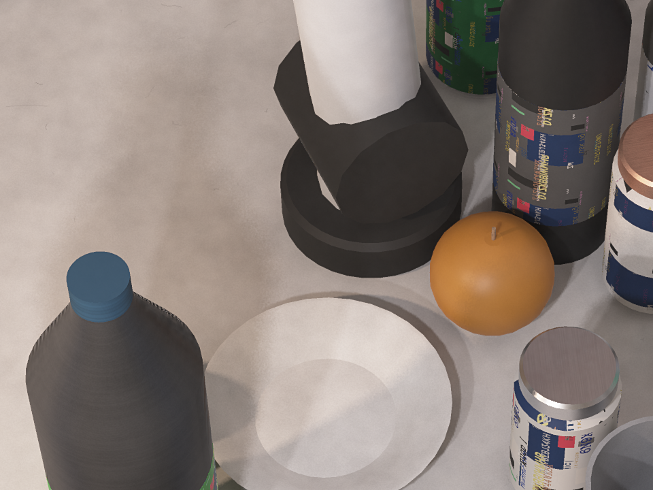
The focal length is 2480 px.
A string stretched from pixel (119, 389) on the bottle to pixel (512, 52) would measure 13.9in.
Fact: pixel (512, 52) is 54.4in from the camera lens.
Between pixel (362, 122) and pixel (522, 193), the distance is 4.5in.
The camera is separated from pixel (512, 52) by 54.4in.
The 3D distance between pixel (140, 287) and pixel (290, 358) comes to 4.3in.
